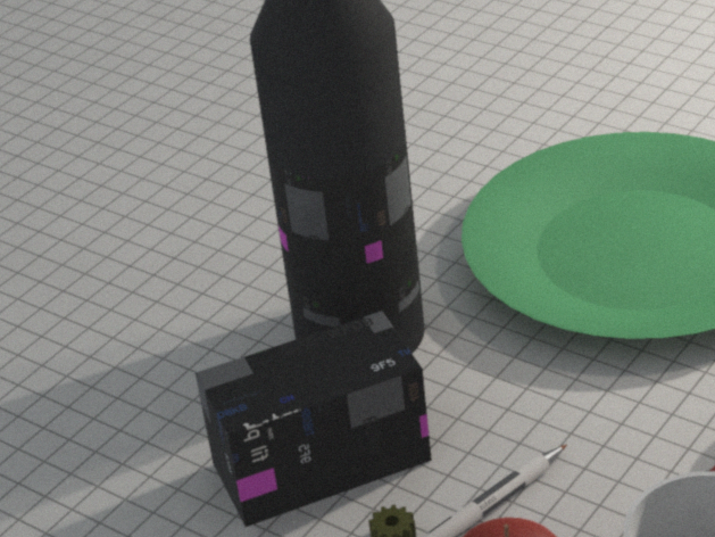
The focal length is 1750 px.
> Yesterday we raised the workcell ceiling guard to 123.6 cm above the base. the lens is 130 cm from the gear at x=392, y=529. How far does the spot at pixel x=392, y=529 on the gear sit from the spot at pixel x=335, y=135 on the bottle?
about 29.9 cm
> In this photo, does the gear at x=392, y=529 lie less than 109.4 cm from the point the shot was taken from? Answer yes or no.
no
